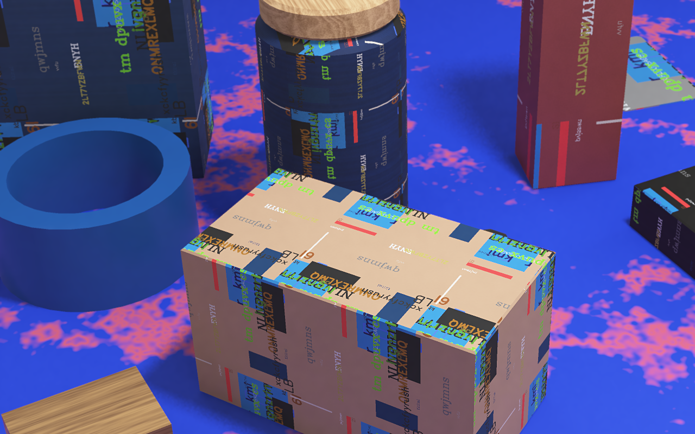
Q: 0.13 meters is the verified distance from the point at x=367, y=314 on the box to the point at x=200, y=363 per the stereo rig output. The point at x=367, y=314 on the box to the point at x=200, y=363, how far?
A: 0.13 meters
